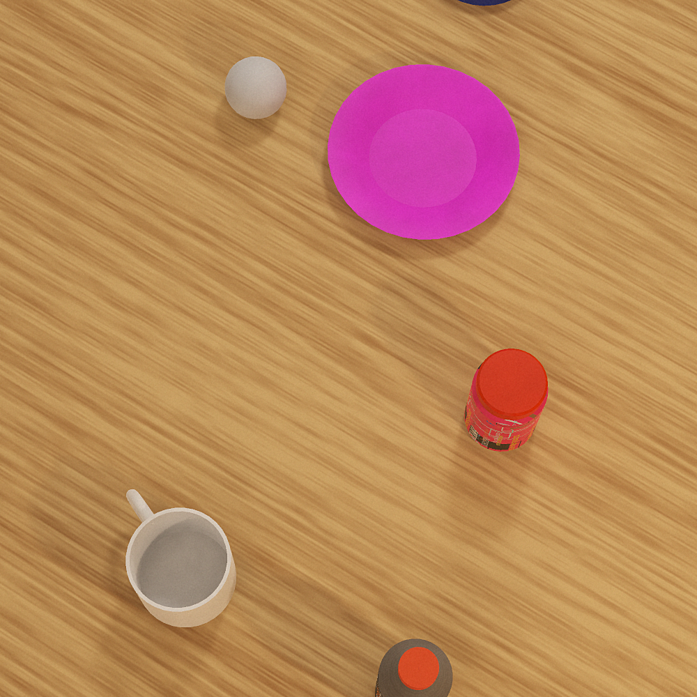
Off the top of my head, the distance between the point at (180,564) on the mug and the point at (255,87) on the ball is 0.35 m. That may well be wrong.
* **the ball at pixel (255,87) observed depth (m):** 1.5
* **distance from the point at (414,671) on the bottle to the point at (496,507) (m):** 0.24
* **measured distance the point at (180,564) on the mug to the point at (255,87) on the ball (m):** 0.43
